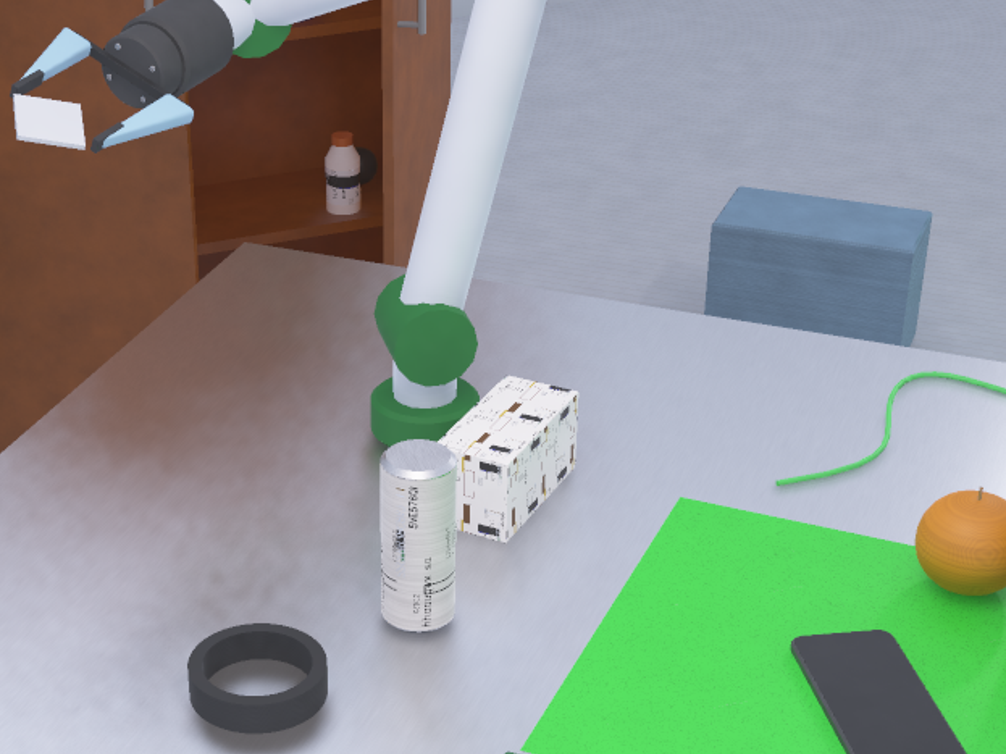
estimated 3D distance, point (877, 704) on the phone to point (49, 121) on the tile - 72 centimetres
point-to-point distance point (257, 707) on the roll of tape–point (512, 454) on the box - 31 centimetres
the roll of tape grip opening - 9 centimetres
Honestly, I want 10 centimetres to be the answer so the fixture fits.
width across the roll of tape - 9 centimetres
